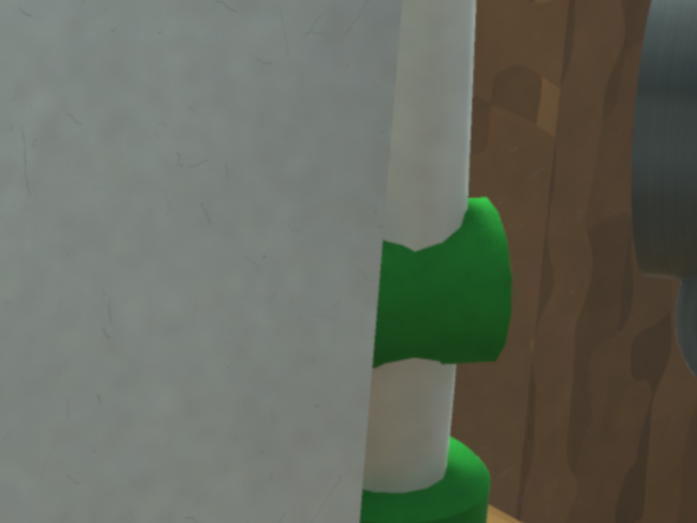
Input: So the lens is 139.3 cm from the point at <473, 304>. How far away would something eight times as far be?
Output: 1114.4 cm.
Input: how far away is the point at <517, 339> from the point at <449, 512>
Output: Approx. 119.3 cm.
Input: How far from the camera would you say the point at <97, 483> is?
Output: Approx. 93.7 cm.
